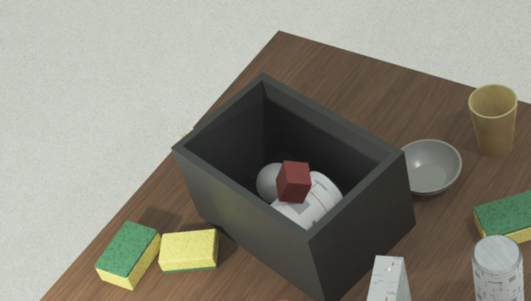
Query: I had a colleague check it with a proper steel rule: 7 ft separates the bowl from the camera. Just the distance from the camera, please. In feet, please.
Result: No need to estimate: it's 7 ft.
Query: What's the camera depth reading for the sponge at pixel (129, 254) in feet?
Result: It's 6.8 ft away.
